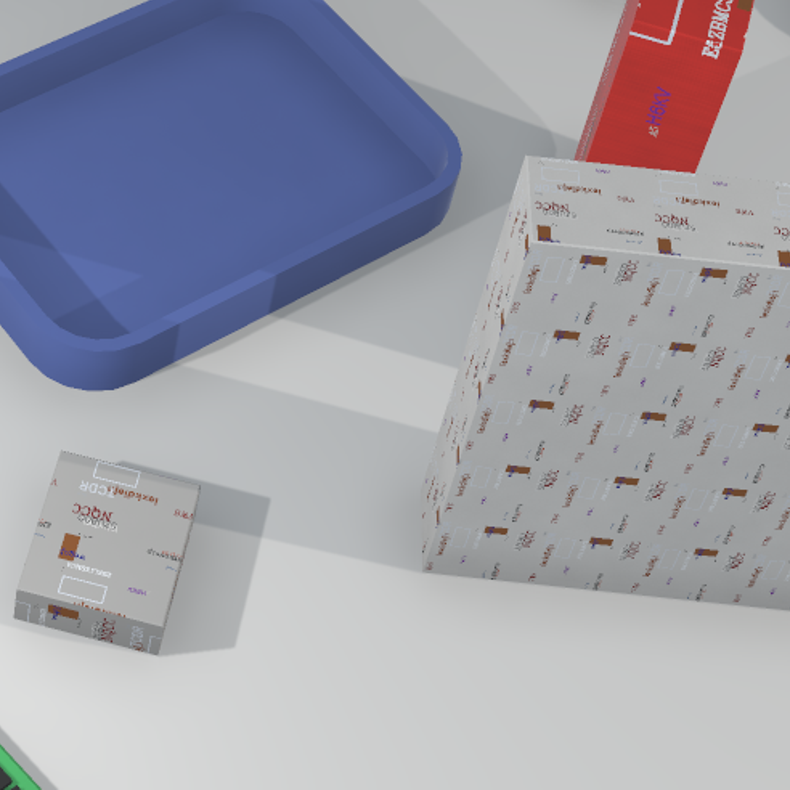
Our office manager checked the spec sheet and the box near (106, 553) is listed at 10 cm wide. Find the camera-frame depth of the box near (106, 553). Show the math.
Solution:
Actual size = 10.0 cm (your figure)
Edge pixels: (36, 533), (179, 571)
Size in pixels = sqrt((179 - 36)^2 + (571 - 533)^2) = 148 px
Focal length: about 2480 px
Distance = focal length * actual size / size in pixels = 2480 * 10.0 / 148 = 167.6 cm
